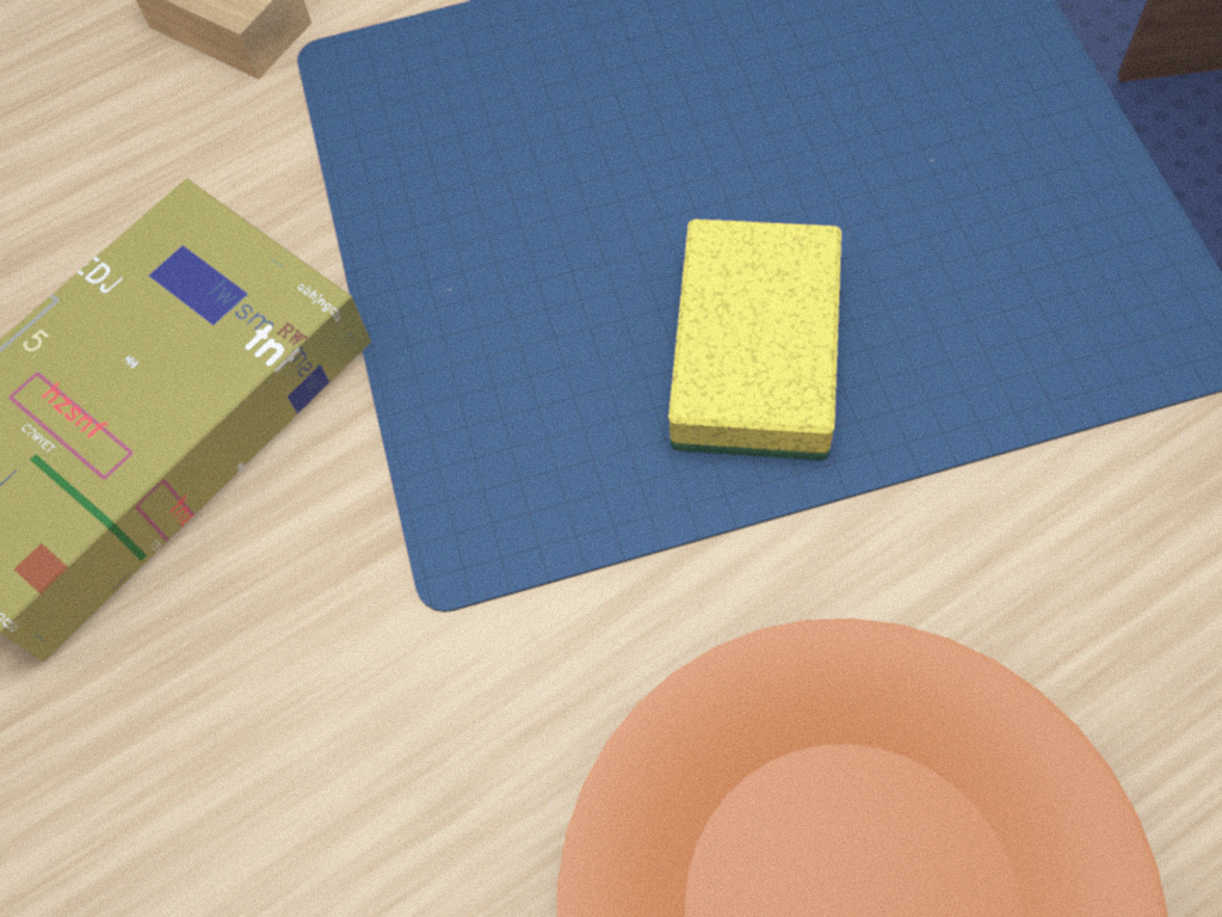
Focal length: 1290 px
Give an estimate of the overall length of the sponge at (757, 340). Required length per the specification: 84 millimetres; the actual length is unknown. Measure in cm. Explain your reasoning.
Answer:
Depth ≈ 51.8 cm
Endpoints: (749, 455), (762, 223)
Size in pixels = sqrt((762 - 749)^2 + (455 - 223)^2) = 232 px
Physical size = depth * size in pixels / focal length = 51.8 * 232 / 1290 = 9.3 cm
